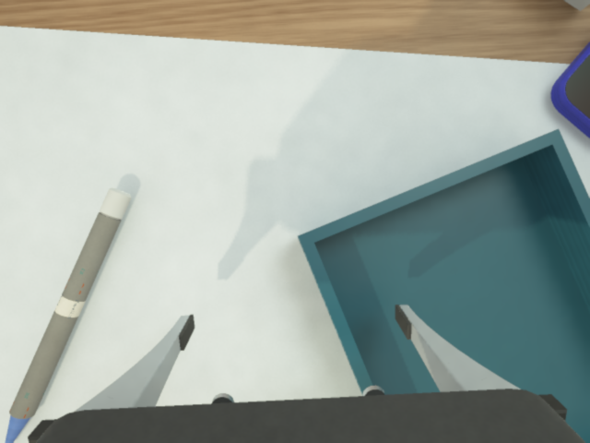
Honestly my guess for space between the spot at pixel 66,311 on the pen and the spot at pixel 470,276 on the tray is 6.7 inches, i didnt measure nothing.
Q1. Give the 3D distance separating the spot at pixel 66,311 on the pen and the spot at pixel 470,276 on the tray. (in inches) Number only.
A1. 7.2

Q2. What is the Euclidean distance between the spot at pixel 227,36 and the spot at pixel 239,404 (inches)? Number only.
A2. 6.4

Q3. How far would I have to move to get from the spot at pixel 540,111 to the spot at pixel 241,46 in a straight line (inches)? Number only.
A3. 5.8

